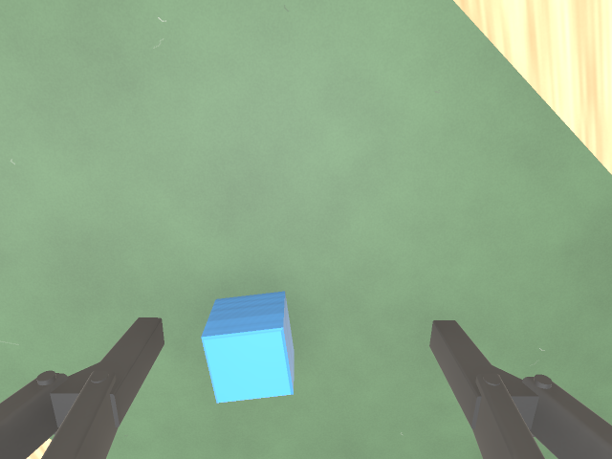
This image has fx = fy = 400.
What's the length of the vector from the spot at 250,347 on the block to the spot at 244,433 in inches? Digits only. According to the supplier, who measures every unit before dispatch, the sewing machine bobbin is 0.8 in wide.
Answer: 3
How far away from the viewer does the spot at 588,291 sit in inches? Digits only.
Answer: 6.7
